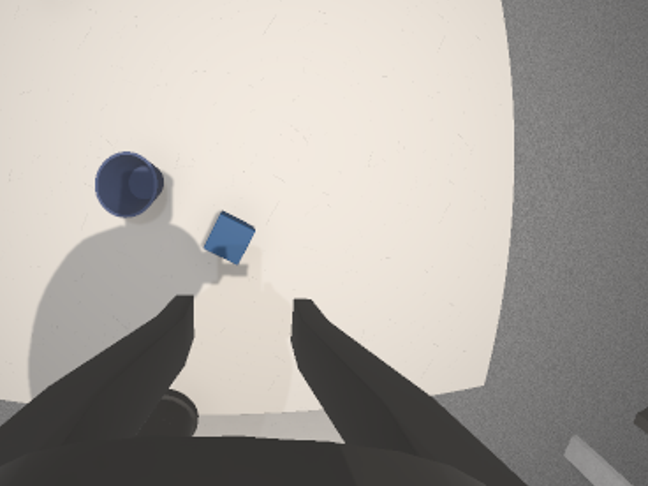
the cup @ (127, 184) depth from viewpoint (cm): 39
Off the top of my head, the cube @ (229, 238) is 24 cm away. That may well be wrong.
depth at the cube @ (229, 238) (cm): 39.5
